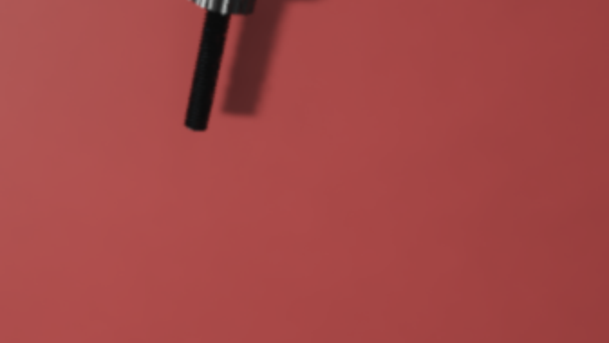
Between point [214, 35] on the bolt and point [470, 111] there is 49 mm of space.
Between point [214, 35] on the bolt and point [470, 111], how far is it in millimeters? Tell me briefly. Straight line: 49 mm.
